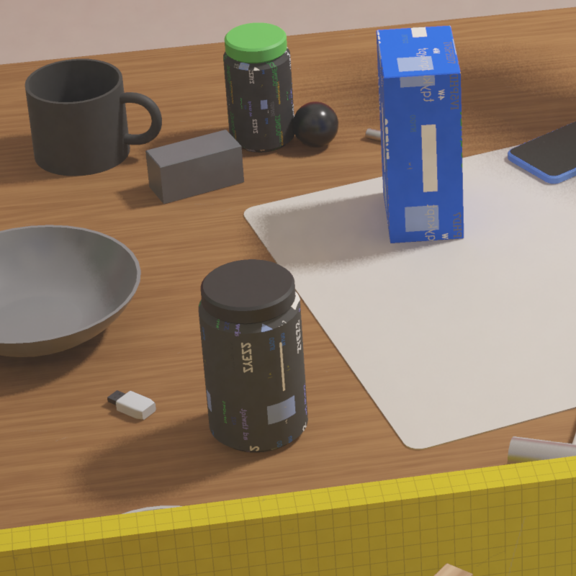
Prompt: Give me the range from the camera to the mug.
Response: 7 ft.

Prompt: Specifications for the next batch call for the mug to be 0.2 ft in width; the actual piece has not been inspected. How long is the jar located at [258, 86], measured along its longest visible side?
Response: 0.4 ft.

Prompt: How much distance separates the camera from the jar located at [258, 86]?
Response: 7.1 ft.

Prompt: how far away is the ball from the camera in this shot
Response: 7.2 ft.

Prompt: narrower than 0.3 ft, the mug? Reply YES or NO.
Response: NO.

